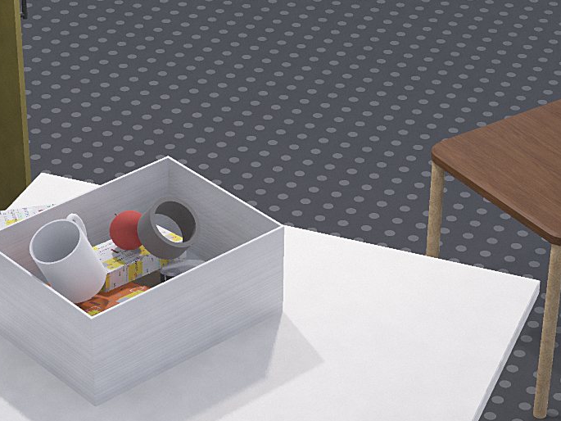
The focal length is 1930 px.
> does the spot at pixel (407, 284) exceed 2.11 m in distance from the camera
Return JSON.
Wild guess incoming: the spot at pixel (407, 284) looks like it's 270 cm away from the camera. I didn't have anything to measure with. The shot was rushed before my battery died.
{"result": true}
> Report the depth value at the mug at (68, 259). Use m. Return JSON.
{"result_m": 3.02}
